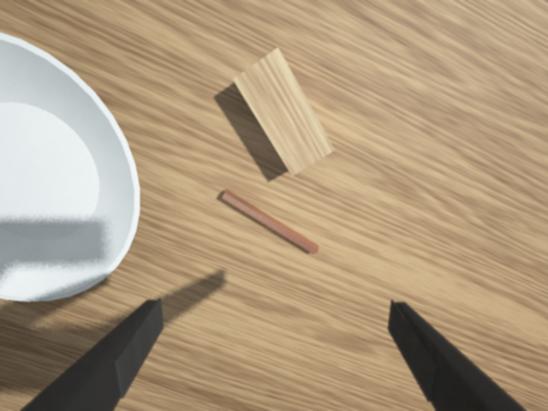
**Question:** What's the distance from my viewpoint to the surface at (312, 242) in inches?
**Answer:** The camera is 7.7 inches from the surface at (312, 242).

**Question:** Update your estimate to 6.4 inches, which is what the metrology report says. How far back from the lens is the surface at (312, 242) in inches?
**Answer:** No need to estimate: it's 6.4 inches.

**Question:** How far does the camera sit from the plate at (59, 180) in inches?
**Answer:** 5.9 inches.

